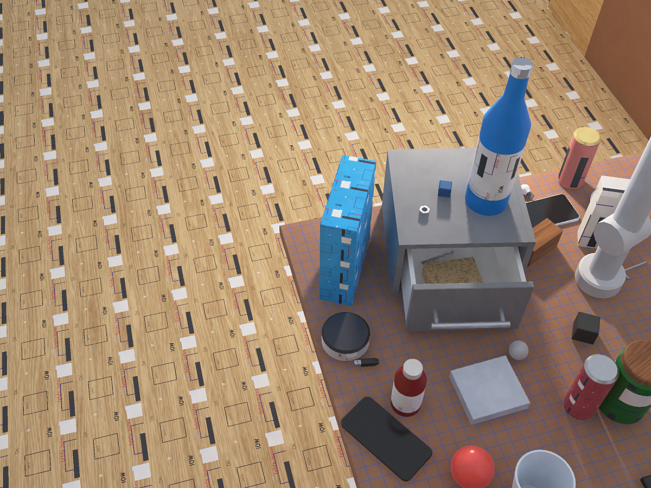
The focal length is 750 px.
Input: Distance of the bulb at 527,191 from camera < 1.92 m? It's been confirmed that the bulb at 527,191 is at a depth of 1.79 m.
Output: Yes.
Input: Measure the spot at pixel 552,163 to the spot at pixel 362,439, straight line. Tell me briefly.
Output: The distance from the spot at pixel 552,163 to the spot at pixel 362,439 is 1.83 m.
